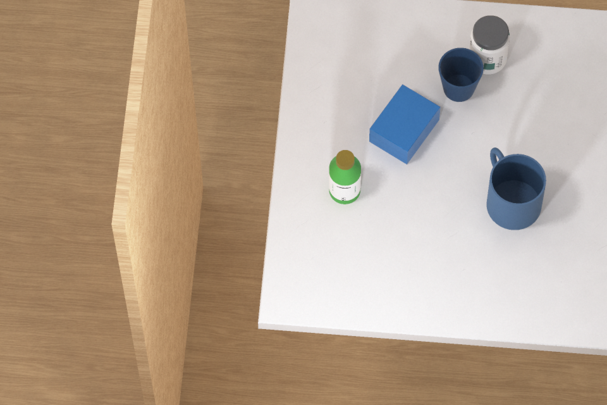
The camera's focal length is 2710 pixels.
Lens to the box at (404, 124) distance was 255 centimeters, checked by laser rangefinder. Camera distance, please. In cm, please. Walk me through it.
Depth = 255.0 cm (as stated)
There's nothing to calculate: the depth is 255.0 cm.
